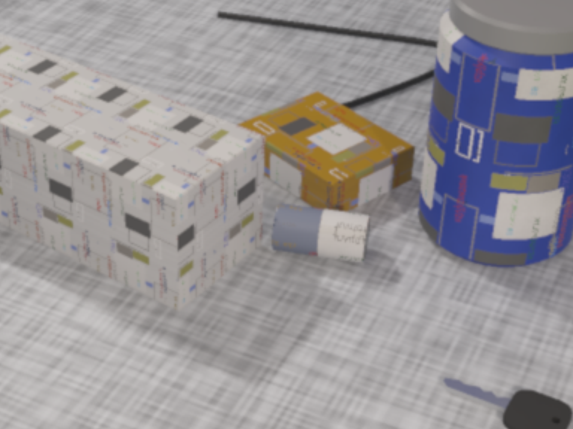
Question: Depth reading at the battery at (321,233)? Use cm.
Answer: 63.9

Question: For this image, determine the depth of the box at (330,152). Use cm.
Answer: 69.6

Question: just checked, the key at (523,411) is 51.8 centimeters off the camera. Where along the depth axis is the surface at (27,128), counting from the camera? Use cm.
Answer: 57.5

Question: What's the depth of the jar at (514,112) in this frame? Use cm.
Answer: 54.9

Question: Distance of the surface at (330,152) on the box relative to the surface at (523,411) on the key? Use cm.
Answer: 19

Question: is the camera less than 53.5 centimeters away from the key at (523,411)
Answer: yes

